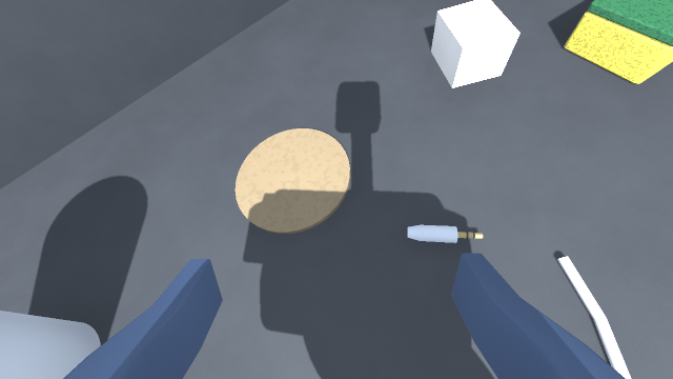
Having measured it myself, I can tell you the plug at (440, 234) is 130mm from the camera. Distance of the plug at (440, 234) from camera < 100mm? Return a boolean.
False
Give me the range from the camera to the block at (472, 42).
156mm.
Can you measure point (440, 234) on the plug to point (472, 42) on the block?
117mm.
